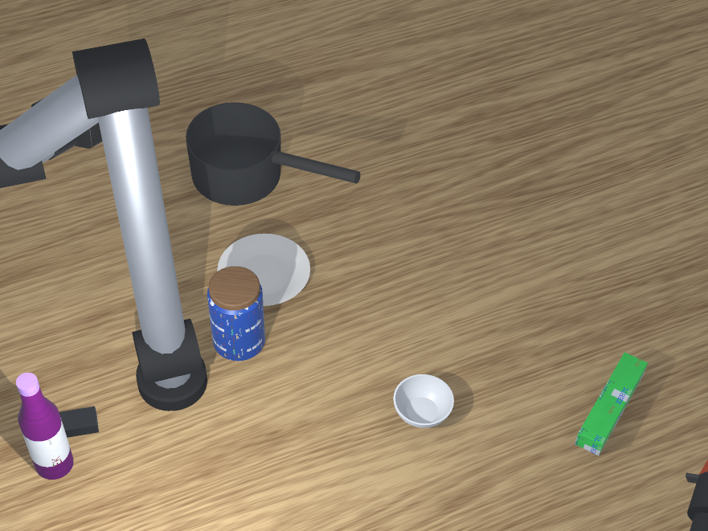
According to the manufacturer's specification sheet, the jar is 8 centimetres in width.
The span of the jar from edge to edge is 8 centimetres.
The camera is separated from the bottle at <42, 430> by 176 centimetres.
